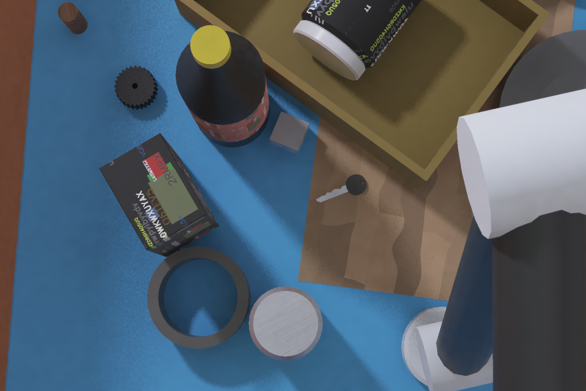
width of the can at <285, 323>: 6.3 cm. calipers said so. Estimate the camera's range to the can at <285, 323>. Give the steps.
Real size ≈ 6.3 cm (given)
Opposite edges: (249, 323), (322, 323)
Apparent size = 322 - 249 = 73 px
Focal length ≈ 1170 px
Distance = focal length * real size / apparent size = 1170 * 6.3 / 73 = 101.0 cm
